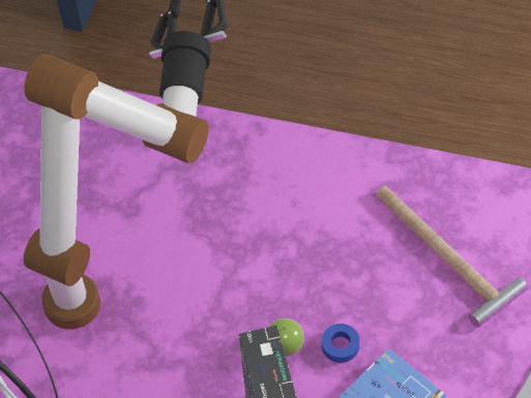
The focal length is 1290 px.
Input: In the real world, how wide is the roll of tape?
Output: It measures about 0.06 m.
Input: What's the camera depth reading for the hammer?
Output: I'd say 2.15 m.
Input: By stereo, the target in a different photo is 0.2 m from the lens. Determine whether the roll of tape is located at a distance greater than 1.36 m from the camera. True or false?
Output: true
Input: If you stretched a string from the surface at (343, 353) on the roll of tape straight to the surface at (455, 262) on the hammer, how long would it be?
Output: Just about 0.25 m.
